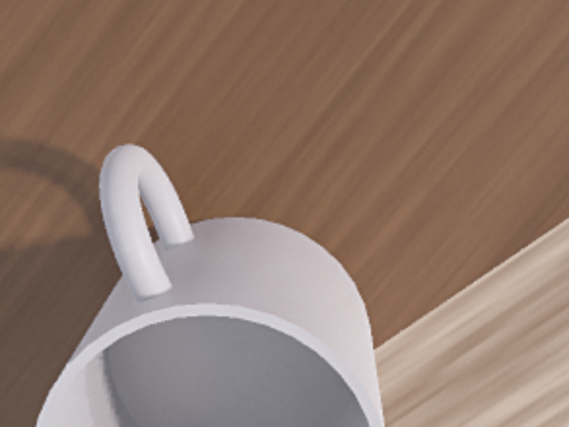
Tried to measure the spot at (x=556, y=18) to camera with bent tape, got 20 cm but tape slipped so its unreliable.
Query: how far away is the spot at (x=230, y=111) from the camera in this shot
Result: about 34 cm
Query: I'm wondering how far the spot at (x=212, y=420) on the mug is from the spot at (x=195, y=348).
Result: about 2.6 cm
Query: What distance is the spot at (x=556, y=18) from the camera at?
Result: about 32.9 cm
